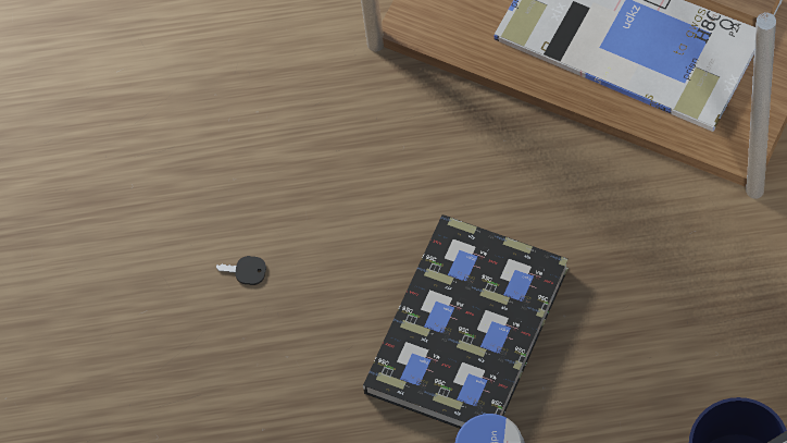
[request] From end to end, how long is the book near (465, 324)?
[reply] Looks like 0.19 m.
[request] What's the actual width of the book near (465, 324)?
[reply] That'd be about 0.13 m.
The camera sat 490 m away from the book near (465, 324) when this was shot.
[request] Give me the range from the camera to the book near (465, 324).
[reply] About 3.05 m, going by the photo. Is 490 m a typo?
